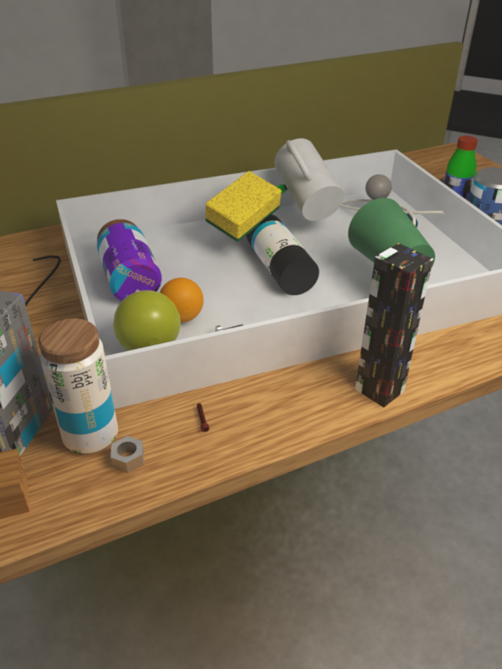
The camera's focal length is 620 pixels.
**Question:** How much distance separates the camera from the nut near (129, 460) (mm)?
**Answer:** I'd say 638 millimetres.

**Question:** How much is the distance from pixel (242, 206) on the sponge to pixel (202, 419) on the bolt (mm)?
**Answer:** Estimated: 357 millimetres.

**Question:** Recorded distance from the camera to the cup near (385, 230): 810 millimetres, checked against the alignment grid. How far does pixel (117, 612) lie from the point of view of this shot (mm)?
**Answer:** Depth: 1329 millimetres.

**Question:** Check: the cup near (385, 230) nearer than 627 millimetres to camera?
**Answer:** No

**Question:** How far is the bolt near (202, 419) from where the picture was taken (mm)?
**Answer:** 699 millimetres.

